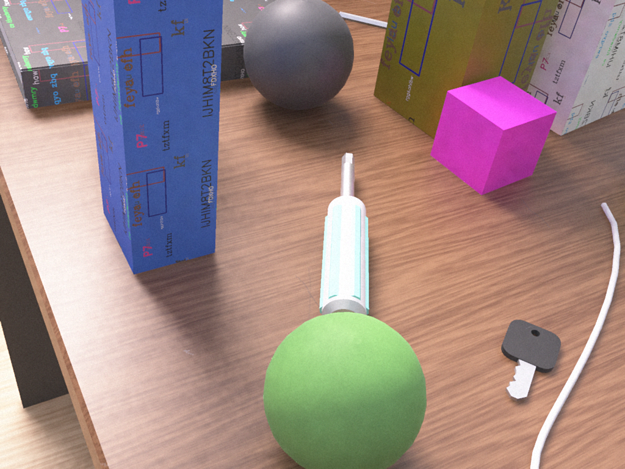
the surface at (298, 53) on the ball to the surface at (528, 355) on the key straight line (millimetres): 204
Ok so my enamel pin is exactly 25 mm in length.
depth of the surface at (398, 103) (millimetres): 446
